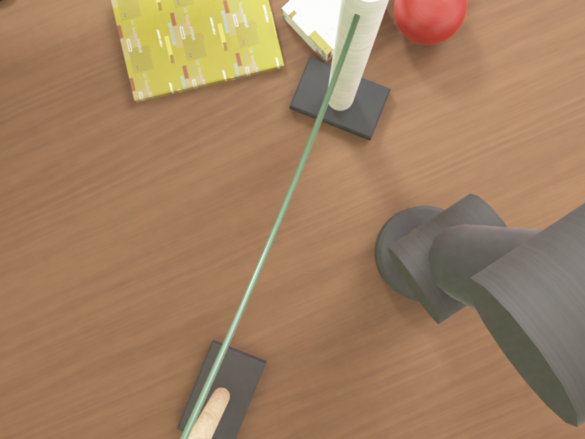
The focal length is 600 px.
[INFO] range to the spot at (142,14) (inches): 26.5
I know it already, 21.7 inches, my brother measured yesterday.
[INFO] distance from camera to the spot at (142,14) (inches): 21.7
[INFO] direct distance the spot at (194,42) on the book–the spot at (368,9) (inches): 11.4
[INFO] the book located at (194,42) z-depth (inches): 21.6
